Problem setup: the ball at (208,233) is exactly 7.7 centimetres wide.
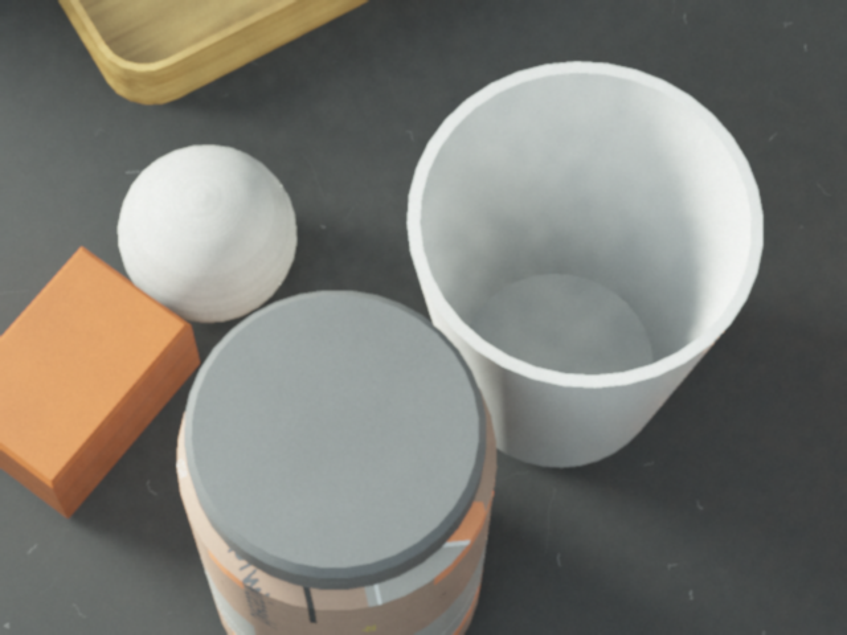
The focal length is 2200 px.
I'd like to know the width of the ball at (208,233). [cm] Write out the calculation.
Actual size = 7.7 cm, as given
No estimate is needed, so the answer is 7.7 cm.
